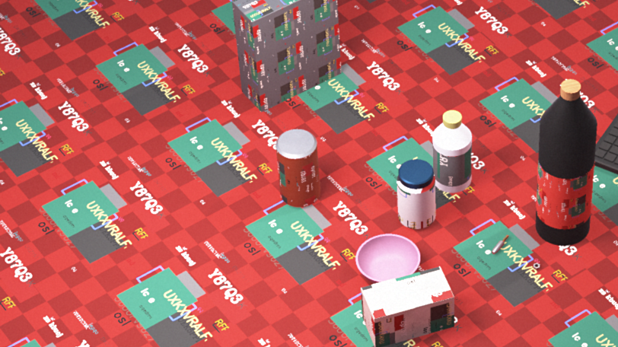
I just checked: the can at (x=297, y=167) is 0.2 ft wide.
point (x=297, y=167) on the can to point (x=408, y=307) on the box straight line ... 1 ft.
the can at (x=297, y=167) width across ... 0.2 ft.
